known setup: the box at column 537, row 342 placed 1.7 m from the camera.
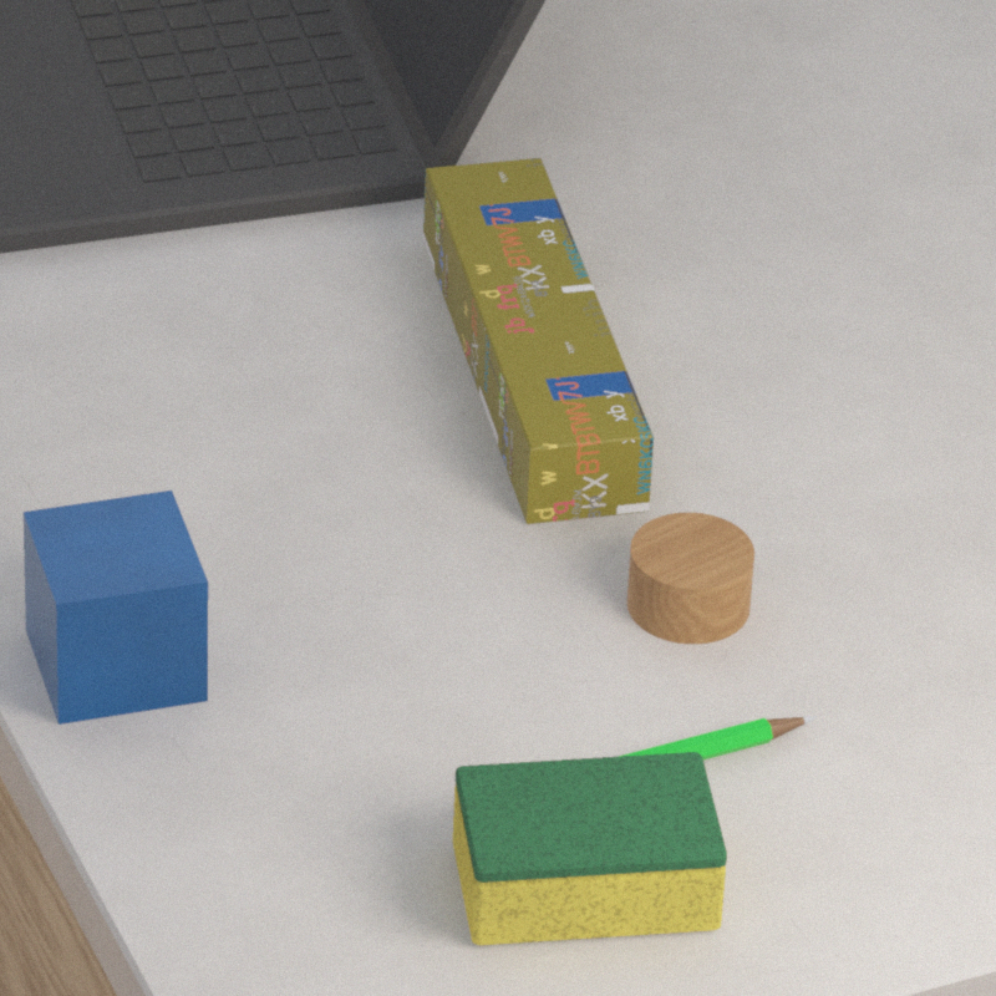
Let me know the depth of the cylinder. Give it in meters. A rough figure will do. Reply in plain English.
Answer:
Relative to the camera, the cylinder sits at a depth of 1.6 m.
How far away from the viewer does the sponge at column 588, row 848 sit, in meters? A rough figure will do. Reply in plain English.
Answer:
The scene depth at the sponge at column 588, row 848 is 1.5 m.
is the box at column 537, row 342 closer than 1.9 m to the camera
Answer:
yes
